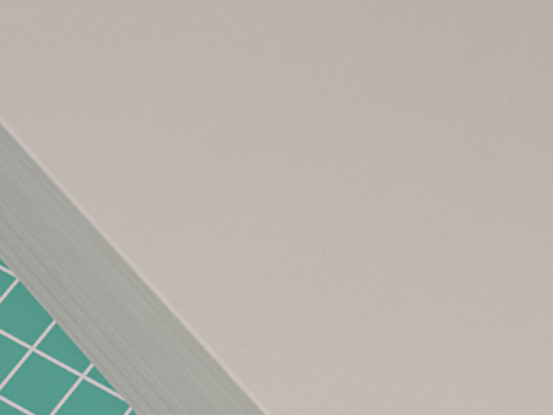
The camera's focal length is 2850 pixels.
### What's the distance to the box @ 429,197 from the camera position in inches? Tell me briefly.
21.7 inches or so.

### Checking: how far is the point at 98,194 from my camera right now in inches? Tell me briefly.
21.9 inches from the camera.

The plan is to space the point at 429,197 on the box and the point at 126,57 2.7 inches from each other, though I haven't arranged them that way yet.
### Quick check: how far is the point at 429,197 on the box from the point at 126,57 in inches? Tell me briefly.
Estimated: 2.8 inches.

